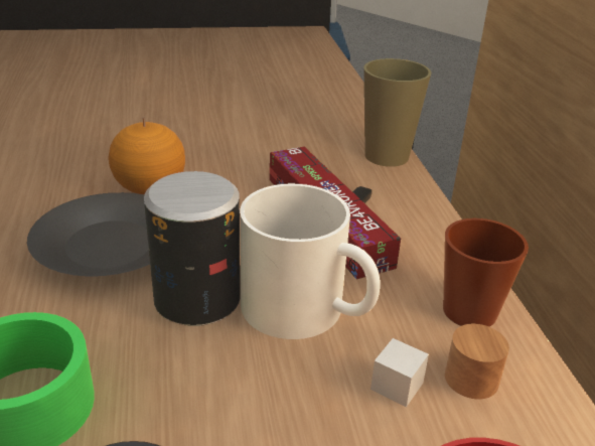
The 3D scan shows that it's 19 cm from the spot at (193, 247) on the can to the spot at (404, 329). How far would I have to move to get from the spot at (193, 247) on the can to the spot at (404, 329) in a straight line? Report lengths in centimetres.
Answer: 19 cm.
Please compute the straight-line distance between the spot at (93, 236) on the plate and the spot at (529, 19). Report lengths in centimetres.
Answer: 91 cm.
